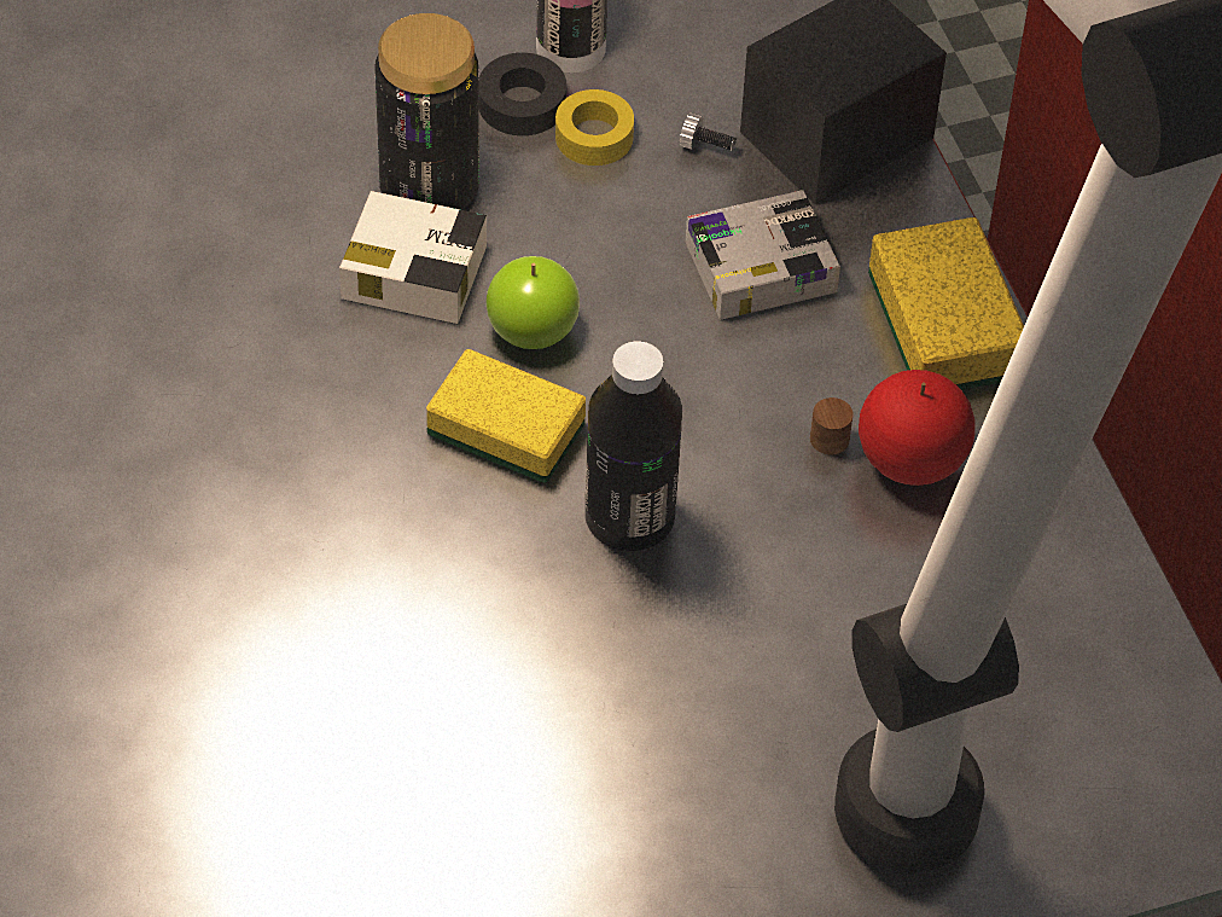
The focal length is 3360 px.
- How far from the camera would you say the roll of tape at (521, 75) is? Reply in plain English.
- In camera coordinates, the roll of tape at (521, 75) has a depth of 2.3 m.
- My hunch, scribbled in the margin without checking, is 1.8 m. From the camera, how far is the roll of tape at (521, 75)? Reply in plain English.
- Along the camera's viewing axis, the roll of tape at (521, 75) is 2.3 m out.
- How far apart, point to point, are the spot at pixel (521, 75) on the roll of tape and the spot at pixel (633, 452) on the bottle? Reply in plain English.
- A string stretched from the spot at pixel (521, 75) on the roll of tape to the spot at pixel (633, 452) on the bottle would measure 0.4 m.
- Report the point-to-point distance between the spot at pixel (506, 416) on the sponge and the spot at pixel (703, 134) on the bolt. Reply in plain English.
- From the spot at pixel (506, 416) on the sponge to the spot at pixel (703, 134) on the bolt it is 0.3 m.
